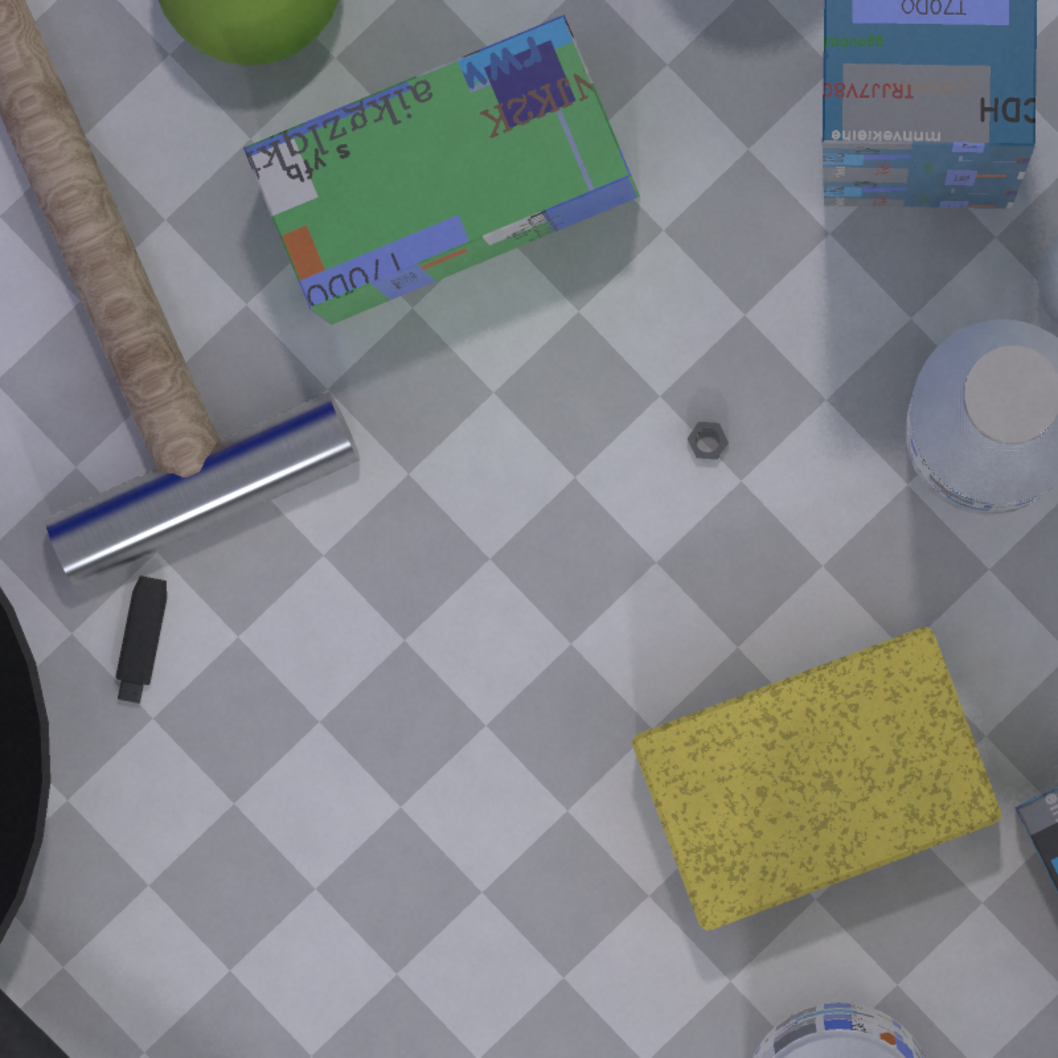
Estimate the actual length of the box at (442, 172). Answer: 0.12 m
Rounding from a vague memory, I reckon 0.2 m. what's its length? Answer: 0.12 m
